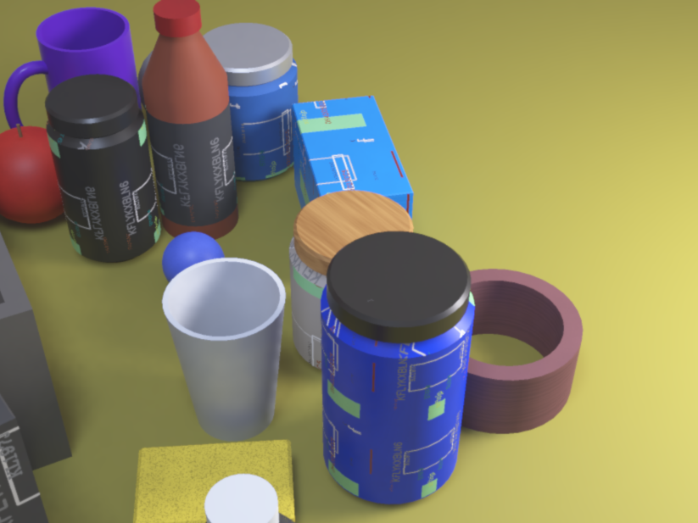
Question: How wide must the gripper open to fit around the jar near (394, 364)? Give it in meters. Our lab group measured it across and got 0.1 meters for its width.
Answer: 0.1 meters

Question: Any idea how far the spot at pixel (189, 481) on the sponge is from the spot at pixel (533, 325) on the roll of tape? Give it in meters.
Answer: 0.326 meters

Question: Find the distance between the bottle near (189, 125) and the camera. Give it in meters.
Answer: 0.937 meters

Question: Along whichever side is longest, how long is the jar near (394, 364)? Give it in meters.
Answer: 0.205 meters

